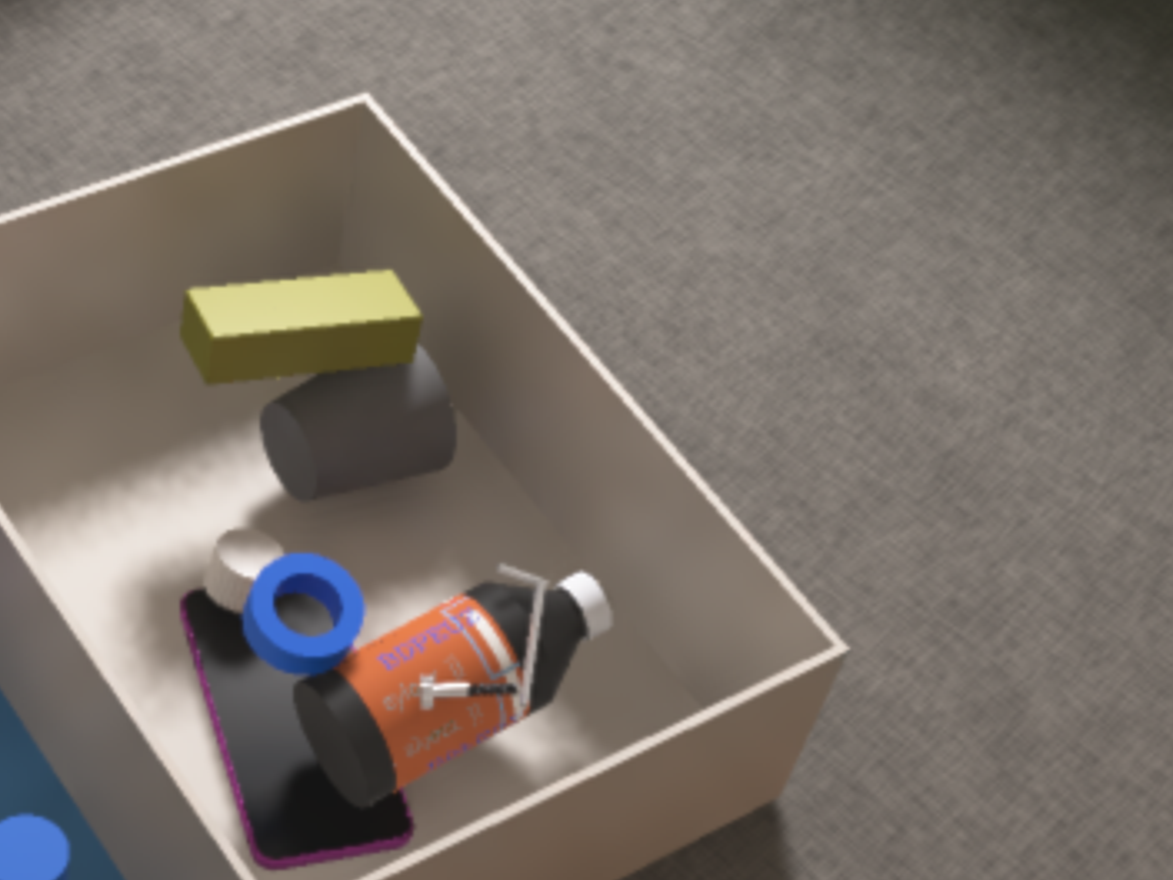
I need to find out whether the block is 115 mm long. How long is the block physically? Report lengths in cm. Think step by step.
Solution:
Depth ≈ 122.5 cm
Endpoints: (181, 339), (416, 313)
Span in the image = √((416 - 181)² + (339 - 313)²) = 236 px
Focal length ≈ 2530 px
Actual span = depth × span in the image / focal length = 122.5 × 236 / 2530 = 11.4 cm
